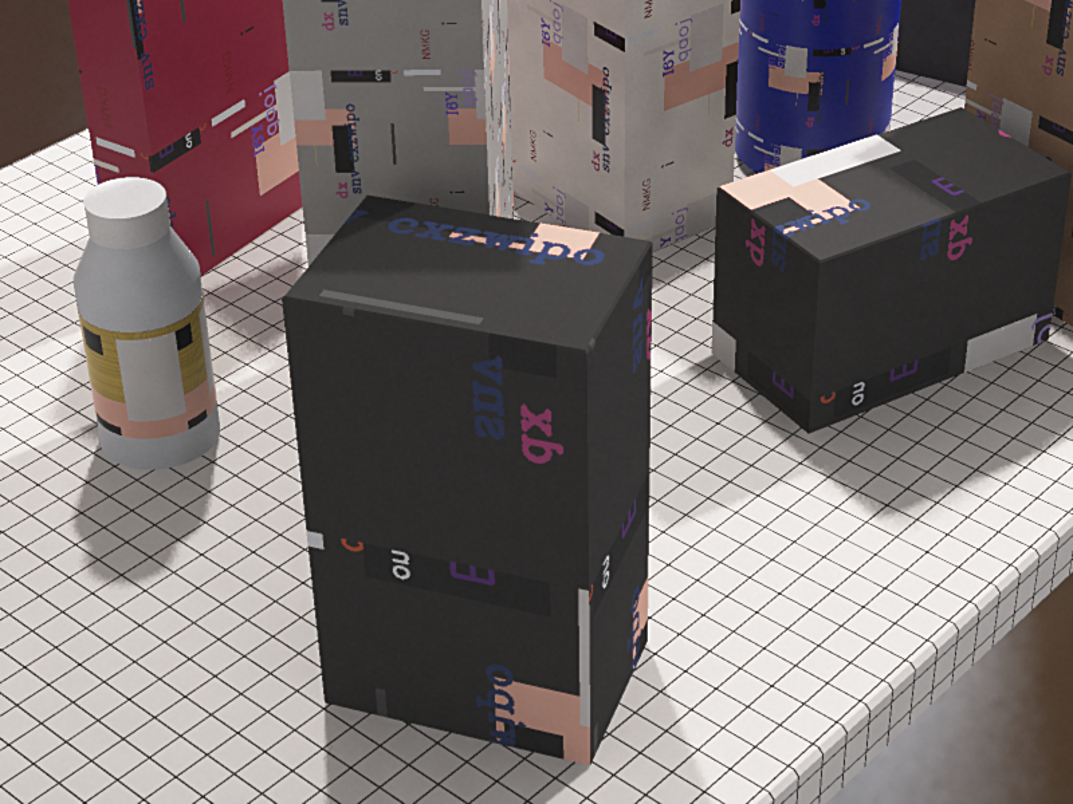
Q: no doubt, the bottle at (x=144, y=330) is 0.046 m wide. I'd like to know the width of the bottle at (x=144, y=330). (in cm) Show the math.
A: Actual span ≈ 4.6 cm, as given
Answer: 4.6 cm
